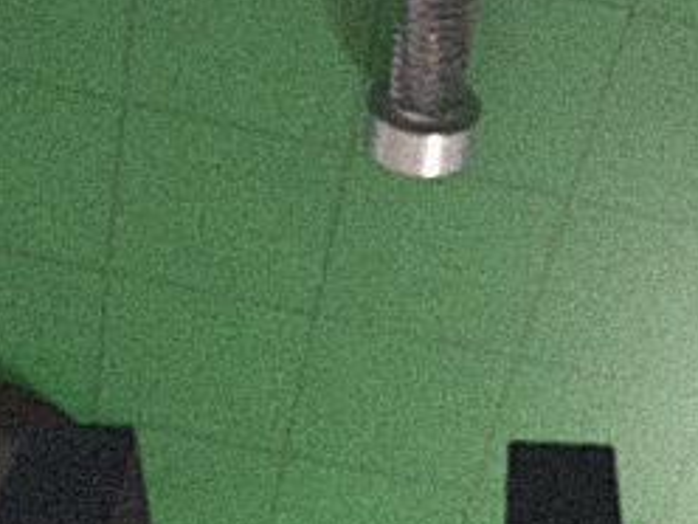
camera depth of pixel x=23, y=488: 13.2 centimetres
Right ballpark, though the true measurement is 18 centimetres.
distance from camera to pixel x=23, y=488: 18 centimetres
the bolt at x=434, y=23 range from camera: 40.2 centimetres
